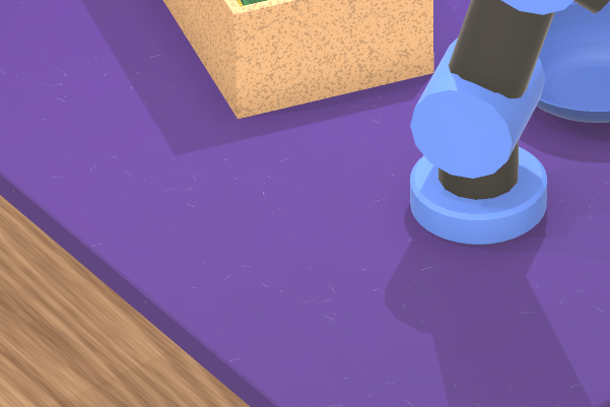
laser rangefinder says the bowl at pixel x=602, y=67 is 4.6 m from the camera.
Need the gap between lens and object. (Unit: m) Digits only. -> 4.6
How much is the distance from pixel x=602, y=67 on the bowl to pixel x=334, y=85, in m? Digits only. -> 0.26
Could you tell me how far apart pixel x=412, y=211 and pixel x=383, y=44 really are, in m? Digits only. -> 0.22
